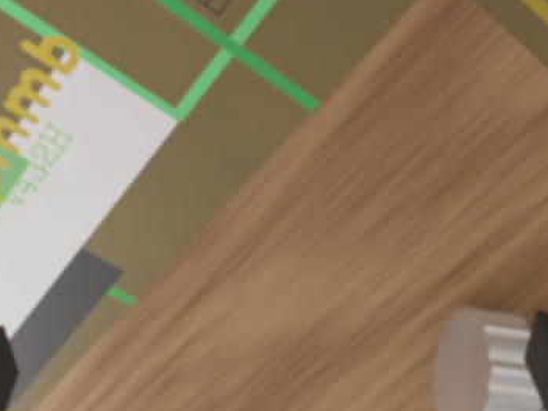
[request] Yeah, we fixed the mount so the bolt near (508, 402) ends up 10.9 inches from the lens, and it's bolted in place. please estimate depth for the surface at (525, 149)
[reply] The depth of the surface at (525, 149) is 11 inches.
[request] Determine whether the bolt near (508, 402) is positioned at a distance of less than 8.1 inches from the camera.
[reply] no
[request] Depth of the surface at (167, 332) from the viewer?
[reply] The distance between the lens and the surface at (167, 332) is 13 inches.
